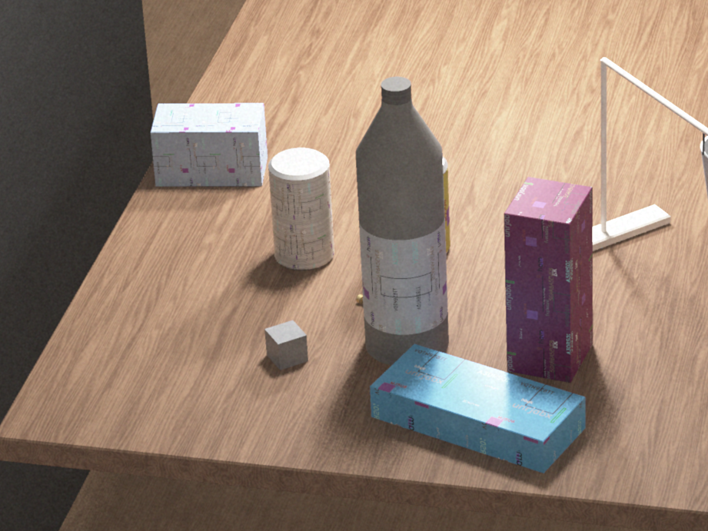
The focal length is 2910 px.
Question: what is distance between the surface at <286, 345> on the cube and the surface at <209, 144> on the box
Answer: 0.39 m.

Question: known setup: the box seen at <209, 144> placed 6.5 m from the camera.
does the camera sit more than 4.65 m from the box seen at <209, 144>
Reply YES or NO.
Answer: YES.

